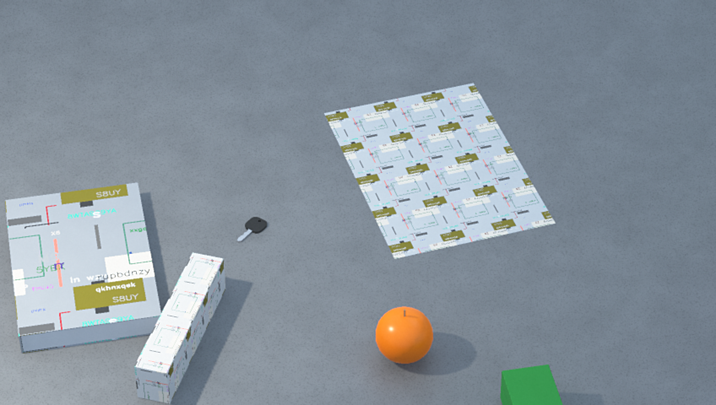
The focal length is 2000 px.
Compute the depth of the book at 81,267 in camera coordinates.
In camera coordinates, the book at 81,267 has a depth of 238 cm.

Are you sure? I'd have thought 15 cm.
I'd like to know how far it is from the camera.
The book at 81,267 is at a depth of 238 cm.

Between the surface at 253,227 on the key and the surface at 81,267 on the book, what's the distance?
From the surface at 253,227 on the key to the surface at 81,267 on the book it is 23 cm.

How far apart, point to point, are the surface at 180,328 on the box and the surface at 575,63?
Between the surface at 180,328 on the box and the surface at 575,63, the distance is 75 cm.

